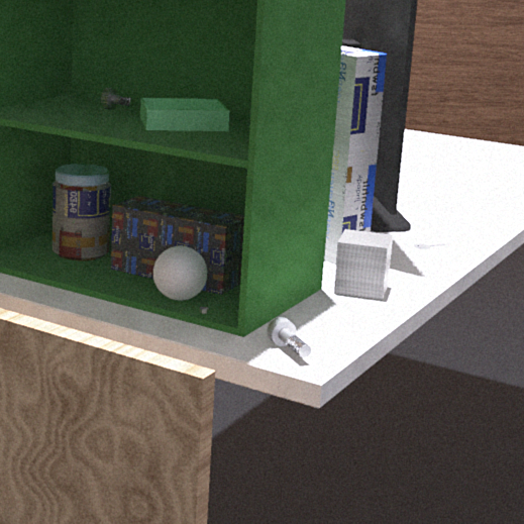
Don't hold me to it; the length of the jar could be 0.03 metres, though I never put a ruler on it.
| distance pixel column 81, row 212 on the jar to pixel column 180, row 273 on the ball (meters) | 0.21 |
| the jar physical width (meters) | 0.08 |
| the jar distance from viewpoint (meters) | 1.48 |
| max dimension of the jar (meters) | 0.13 |
